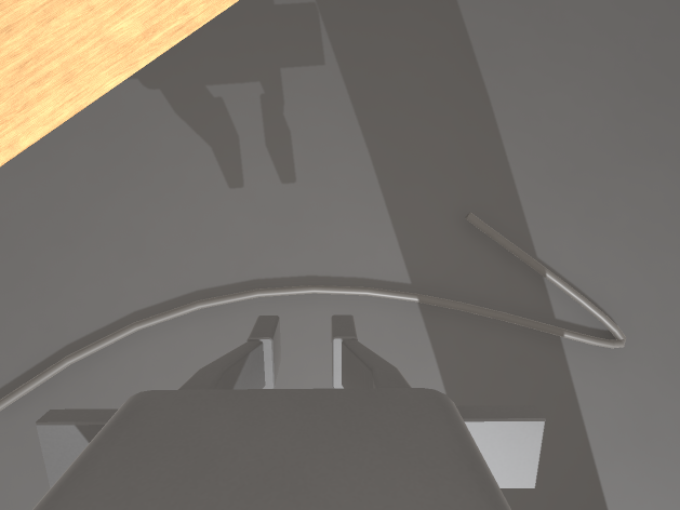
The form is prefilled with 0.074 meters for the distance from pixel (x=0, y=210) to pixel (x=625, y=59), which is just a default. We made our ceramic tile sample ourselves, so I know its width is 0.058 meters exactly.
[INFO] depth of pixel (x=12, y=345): 0.208 meters
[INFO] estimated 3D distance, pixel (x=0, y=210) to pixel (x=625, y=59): 0.456 meters
